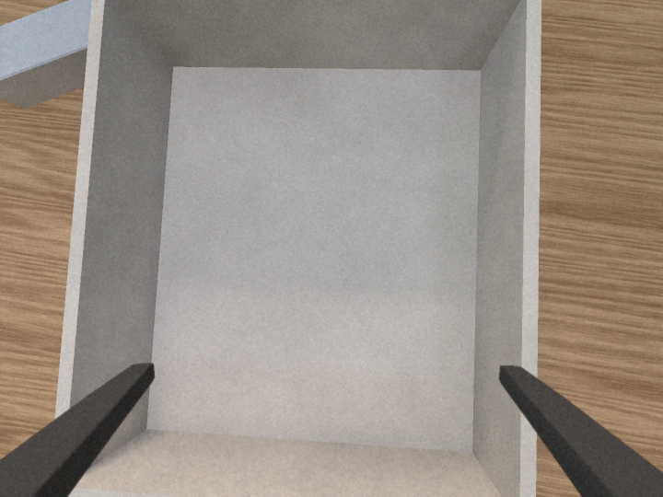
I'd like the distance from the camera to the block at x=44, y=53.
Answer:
The block at x=44, y=53 is at a depth of 0.24 m.
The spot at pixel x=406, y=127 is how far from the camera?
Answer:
The spot at pixel x=406, y=127 has a depth from the camera of 0.25 m.
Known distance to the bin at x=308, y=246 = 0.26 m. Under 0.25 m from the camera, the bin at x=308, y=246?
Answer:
No
